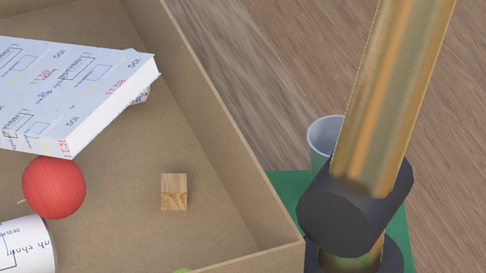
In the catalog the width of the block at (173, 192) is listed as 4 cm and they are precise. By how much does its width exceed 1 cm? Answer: 3 cm.
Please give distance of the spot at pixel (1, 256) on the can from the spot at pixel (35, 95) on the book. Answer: 26 cm.
